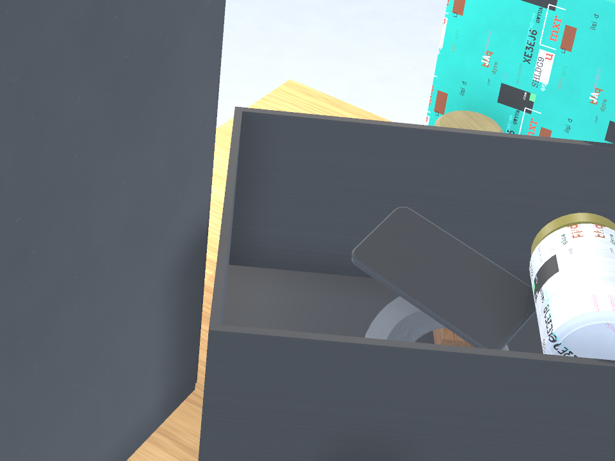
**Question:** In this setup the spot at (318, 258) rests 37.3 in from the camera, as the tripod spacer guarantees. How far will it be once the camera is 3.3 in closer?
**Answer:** That comes to 34 in.

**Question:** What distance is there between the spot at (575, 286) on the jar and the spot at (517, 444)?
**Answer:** Straight line: 3.6 in.

